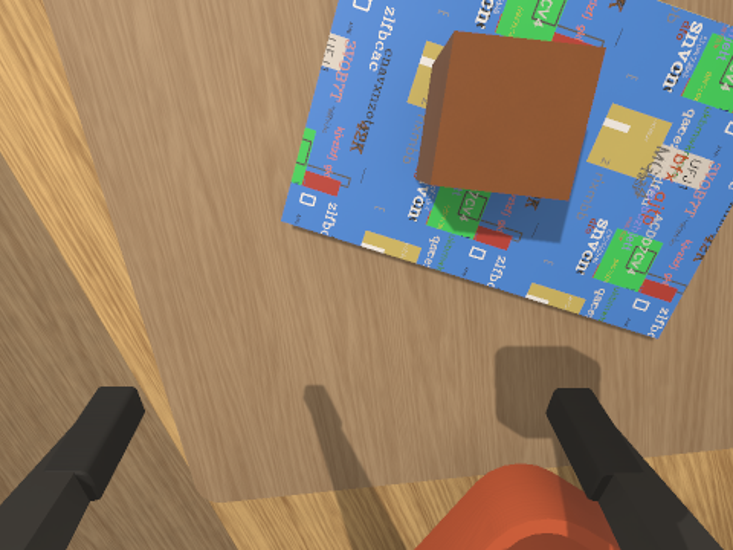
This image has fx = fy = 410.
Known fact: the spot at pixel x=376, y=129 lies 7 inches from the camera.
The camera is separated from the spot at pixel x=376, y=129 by 7 inches.
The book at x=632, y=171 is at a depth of 7 inches.
